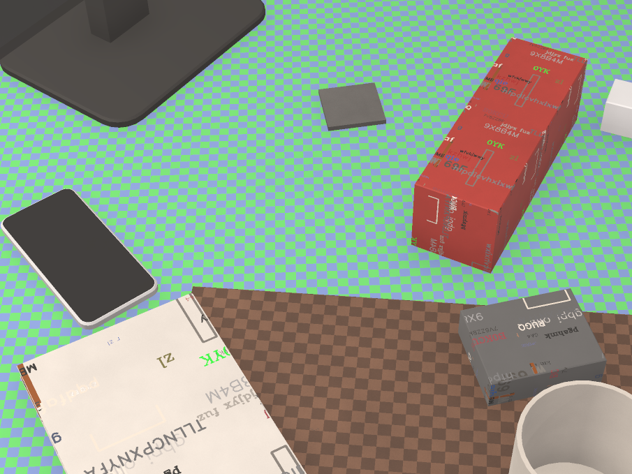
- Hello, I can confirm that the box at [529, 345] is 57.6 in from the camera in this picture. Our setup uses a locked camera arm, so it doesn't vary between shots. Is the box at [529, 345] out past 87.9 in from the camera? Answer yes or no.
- no
